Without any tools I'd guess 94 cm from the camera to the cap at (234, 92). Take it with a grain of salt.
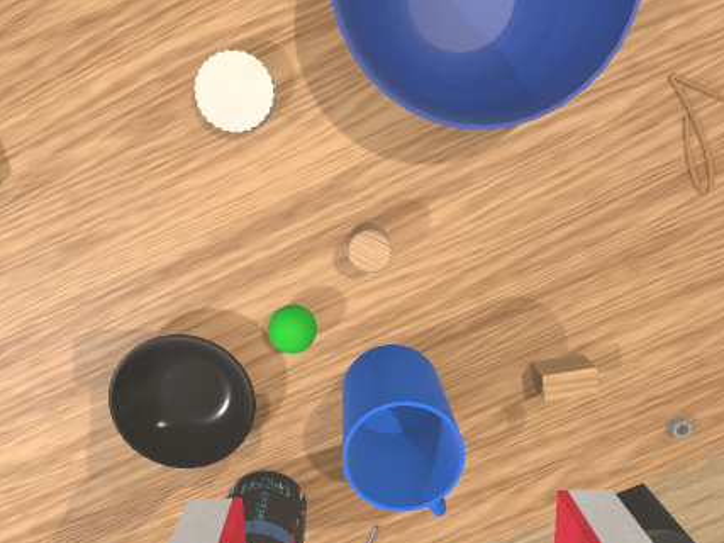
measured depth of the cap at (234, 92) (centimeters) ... 38
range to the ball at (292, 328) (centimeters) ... 41
